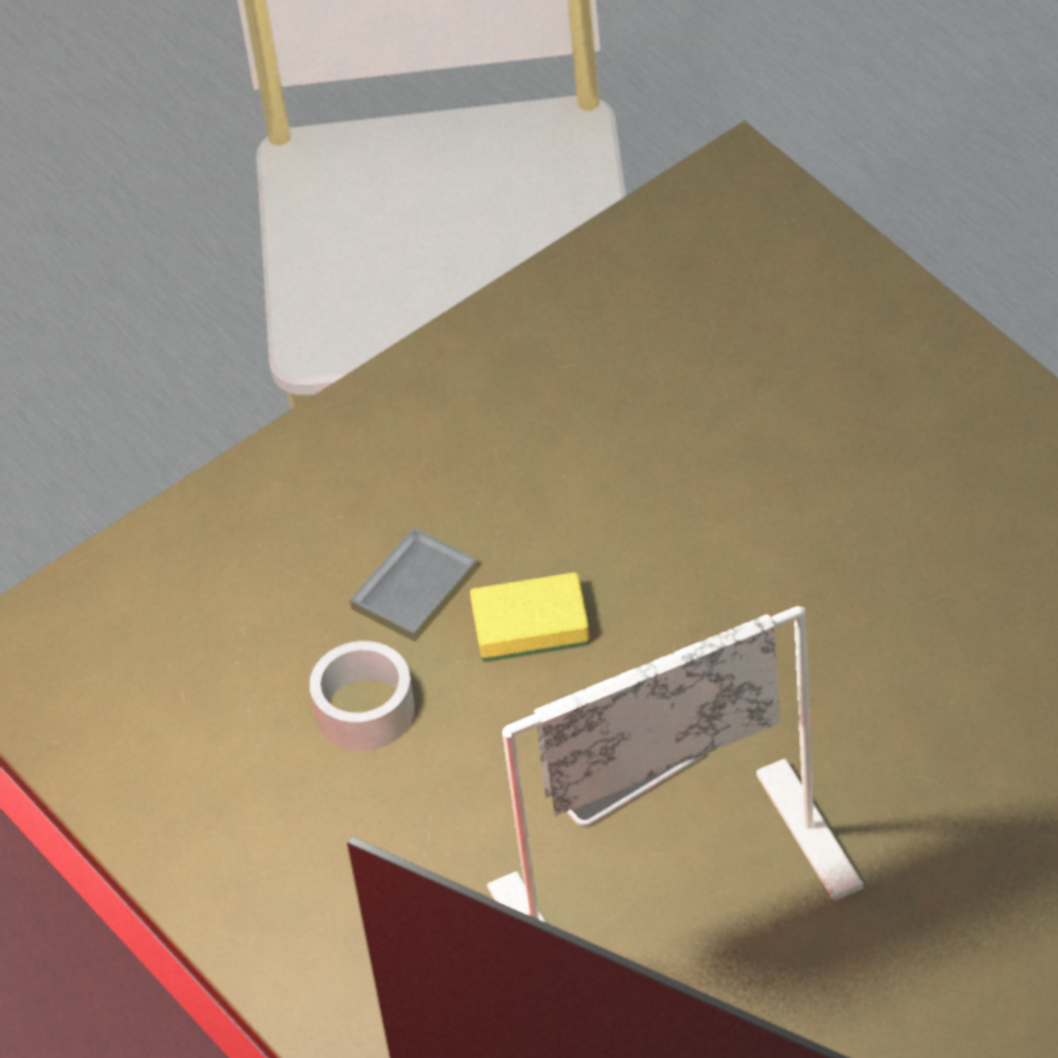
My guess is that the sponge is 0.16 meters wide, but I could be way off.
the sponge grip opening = 0.07 meters.
